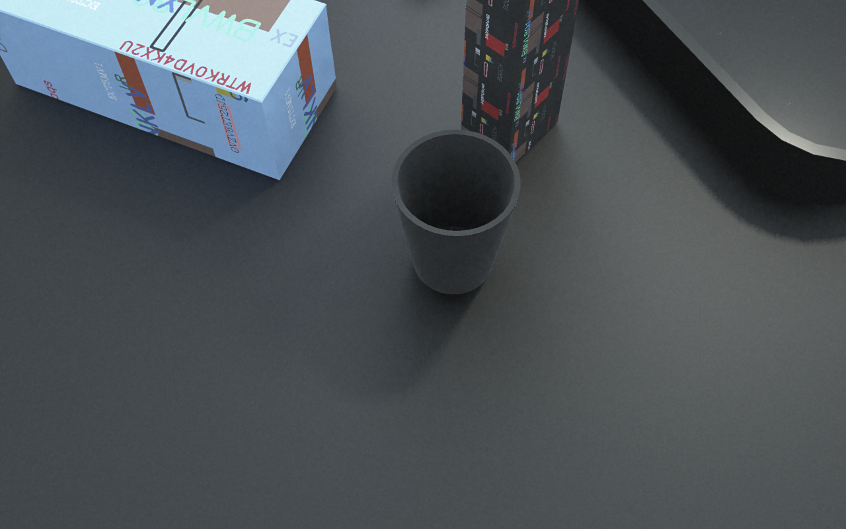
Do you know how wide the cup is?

6.1cm

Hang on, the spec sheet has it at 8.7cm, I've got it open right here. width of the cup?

8.7cm

